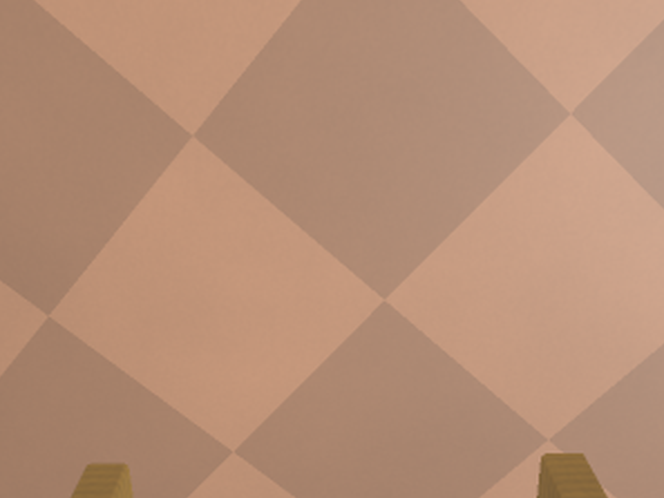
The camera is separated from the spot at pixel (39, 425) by 5.9 inches.
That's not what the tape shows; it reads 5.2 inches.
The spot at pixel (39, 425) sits 5.2 inches from the camera.
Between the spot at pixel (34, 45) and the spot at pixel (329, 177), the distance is 1.7 inches.
